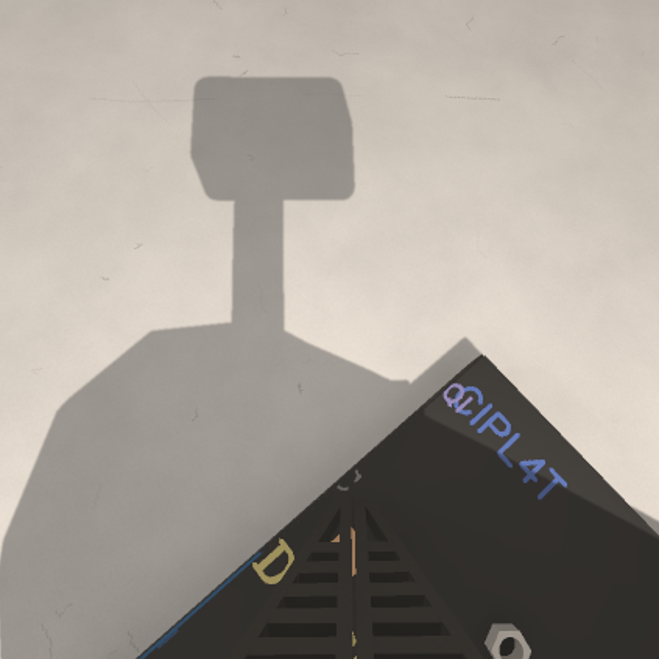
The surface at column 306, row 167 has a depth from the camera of 0.173 m.
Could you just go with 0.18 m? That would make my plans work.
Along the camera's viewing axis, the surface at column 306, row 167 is 0.173 m out.
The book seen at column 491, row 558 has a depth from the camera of 0.104 m.
